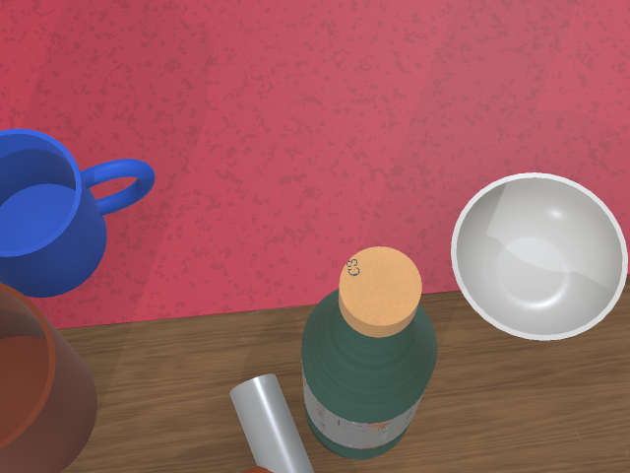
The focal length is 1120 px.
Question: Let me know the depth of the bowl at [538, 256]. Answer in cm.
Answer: 65 cm

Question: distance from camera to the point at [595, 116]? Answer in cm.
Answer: 68 cm

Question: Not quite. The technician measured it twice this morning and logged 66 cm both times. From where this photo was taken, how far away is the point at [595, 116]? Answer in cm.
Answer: 66 cm

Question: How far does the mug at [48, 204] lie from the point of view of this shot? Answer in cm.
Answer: 64 cm

